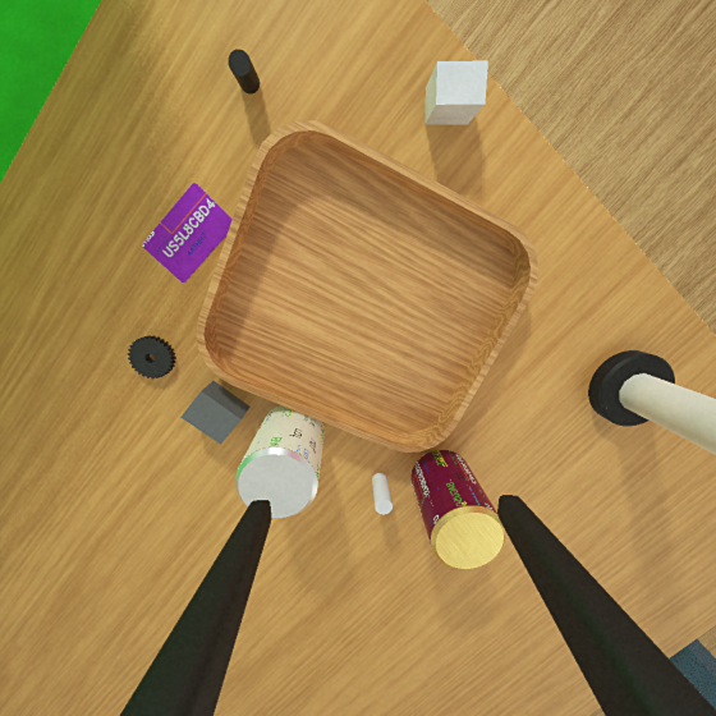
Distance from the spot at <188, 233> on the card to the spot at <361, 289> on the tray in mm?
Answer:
186 mm
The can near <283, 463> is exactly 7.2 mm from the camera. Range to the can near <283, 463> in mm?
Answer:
It looks closer to 292 mm, so I'd double-check that 7.2 mm.
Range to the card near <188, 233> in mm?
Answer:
342 mm
